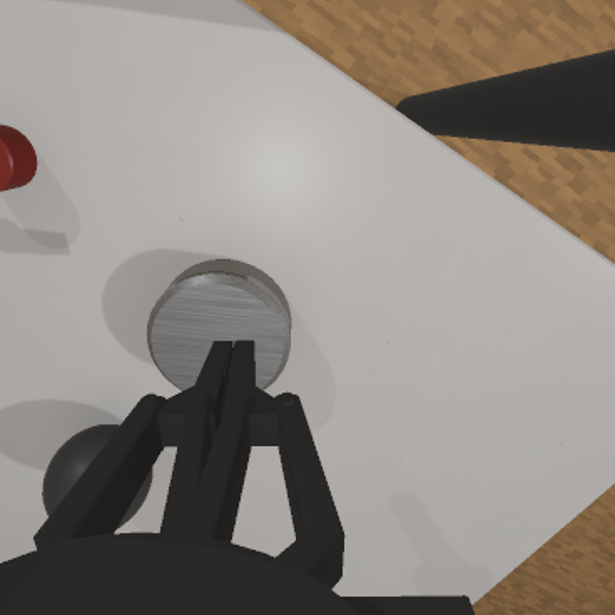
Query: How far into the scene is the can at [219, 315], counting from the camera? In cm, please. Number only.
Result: 23.2
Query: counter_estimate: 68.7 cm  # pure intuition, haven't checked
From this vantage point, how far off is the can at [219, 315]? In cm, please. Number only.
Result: 23.2
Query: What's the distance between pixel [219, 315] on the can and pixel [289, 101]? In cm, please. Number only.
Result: 12.6
